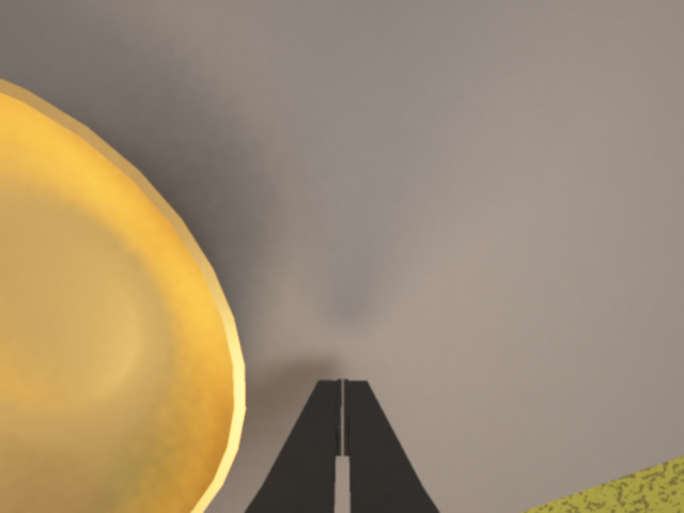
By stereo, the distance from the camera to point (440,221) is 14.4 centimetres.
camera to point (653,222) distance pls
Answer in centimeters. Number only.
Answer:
14.4
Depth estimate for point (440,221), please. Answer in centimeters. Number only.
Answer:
14.4
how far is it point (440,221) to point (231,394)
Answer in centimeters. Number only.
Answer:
10.3
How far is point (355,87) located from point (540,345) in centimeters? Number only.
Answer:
13.5
